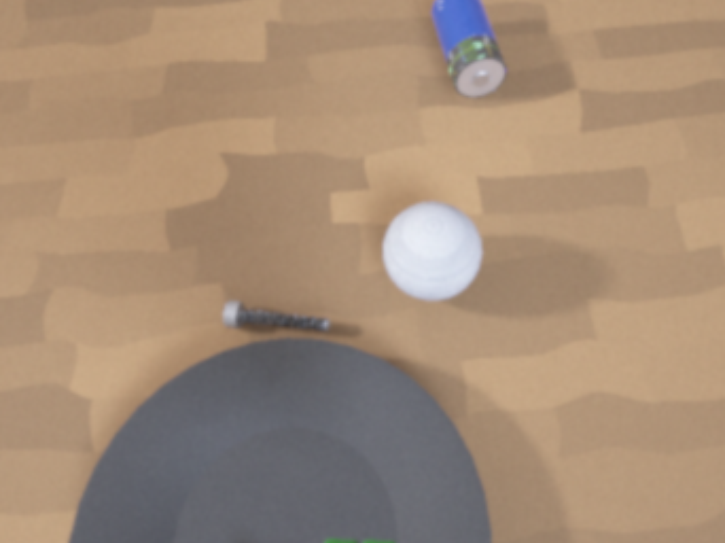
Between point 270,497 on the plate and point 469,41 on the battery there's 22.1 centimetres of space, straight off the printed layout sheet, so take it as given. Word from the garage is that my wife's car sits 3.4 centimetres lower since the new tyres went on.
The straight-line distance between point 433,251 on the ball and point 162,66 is 19.9 centimetres.
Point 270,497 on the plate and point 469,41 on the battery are 22.1 centimetres apart.
